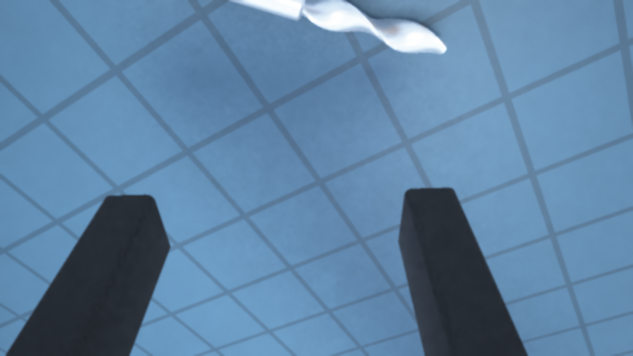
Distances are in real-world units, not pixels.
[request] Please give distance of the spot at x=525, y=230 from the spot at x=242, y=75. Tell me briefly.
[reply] About 184 millimetres apart.
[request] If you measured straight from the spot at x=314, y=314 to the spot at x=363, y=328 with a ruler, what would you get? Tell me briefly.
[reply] Around 39 millimetres, point to point.
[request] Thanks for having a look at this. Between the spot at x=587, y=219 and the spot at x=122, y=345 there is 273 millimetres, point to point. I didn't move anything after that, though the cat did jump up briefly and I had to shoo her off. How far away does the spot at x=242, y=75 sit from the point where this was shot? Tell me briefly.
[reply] 209 millimetres from the camera.
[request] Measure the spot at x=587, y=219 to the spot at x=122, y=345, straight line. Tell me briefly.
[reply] 273 millimetres
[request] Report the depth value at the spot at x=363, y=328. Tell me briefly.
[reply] 333 millimetres from the camera.
